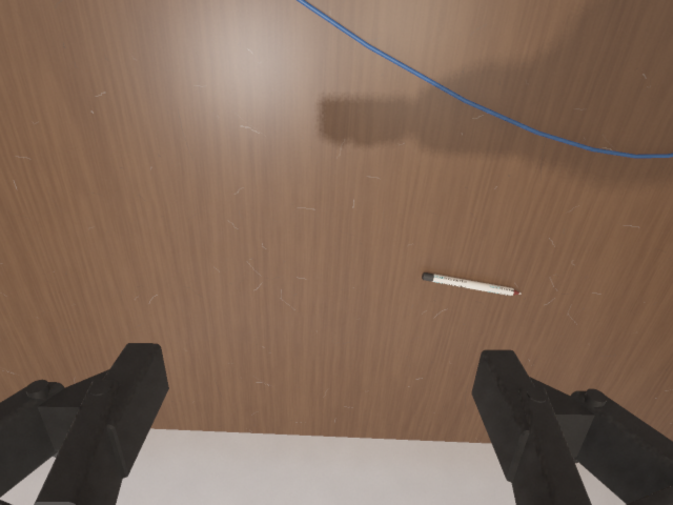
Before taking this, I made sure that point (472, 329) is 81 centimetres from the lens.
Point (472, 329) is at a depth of 81 centimetres.
